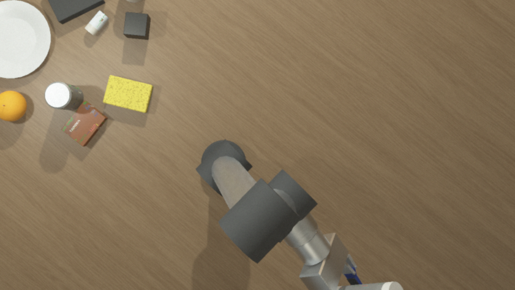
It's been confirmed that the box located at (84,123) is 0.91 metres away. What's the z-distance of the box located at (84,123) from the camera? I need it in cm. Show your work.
Depth = 91.0 cm (from the question)
There's nothing to calculate: the depth is 91.0 cm.
